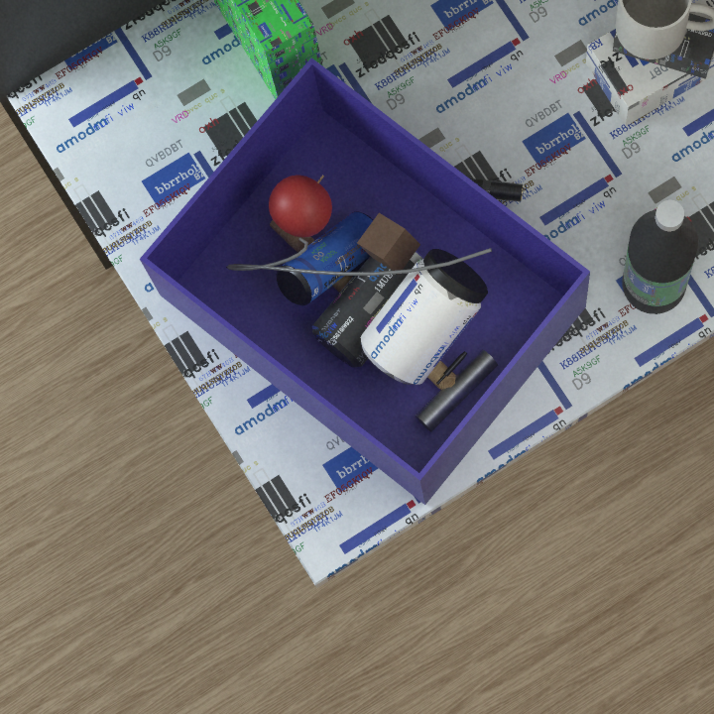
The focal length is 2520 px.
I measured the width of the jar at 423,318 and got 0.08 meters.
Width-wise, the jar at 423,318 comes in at 0.08 meters.
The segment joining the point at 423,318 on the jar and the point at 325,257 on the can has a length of 0.15 meters.
